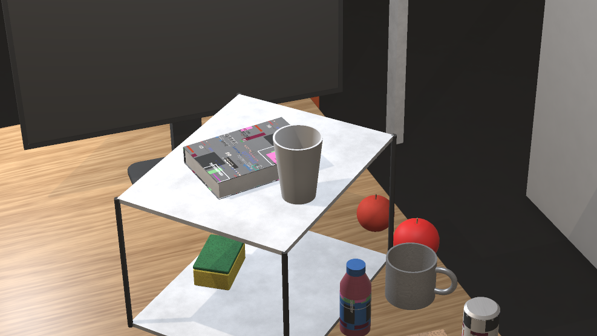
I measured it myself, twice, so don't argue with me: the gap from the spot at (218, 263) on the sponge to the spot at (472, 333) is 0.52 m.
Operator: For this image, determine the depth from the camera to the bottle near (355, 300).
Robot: 2.31 m.
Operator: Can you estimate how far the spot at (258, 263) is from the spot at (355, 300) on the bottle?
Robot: 0.29 m.
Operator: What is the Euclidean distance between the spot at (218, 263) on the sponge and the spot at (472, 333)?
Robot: 0.52 m.
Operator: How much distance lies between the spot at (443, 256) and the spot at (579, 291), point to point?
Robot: 0.43 m.
